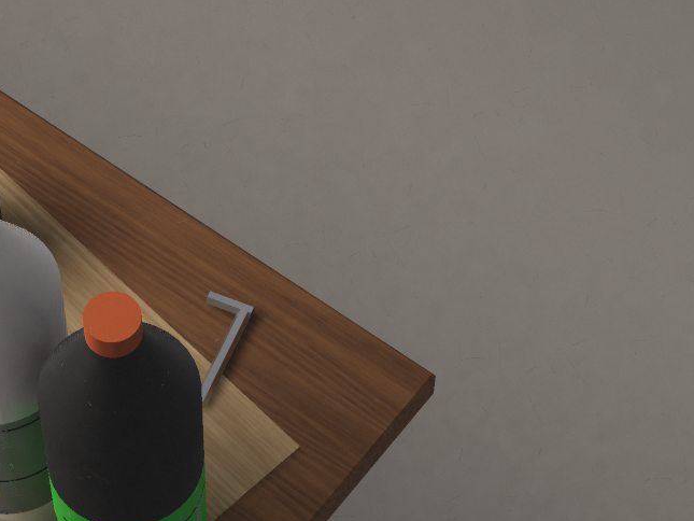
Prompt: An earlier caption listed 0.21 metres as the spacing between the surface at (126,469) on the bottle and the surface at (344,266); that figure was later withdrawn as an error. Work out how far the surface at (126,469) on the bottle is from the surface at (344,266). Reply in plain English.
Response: About 1.33 metres apart.

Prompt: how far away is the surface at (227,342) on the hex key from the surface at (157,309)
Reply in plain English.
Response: approx 0.06 metres

